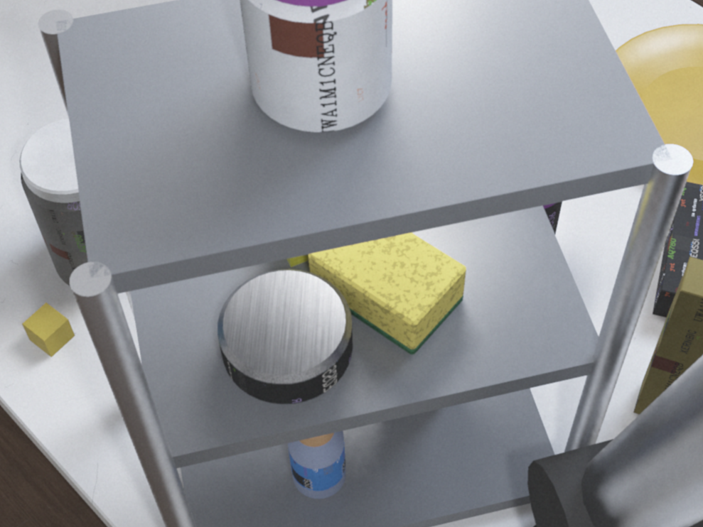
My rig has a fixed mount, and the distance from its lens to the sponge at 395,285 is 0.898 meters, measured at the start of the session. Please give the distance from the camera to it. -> The distance between the lens and the sponge at 395,285 is 0.898 meters.
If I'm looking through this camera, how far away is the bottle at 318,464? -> The bottle at 318,464 is at a depth of 1.048 meters.
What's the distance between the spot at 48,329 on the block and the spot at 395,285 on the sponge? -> The direct distance between the spot at 48,329 on the block and the spot at 395,285 on the sponge works out to 0.471 meters.
